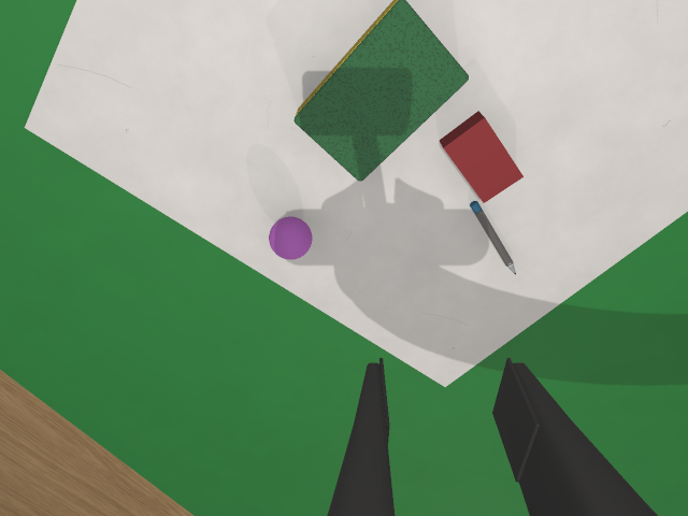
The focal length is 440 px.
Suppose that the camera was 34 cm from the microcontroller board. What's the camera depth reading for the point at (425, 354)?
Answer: Roughly 51 cm.
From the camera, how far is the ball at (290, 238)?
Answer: Roughly 39 cm.
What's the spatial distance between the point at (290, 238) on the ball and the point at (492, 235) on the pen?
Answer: Roughly 19 cm.
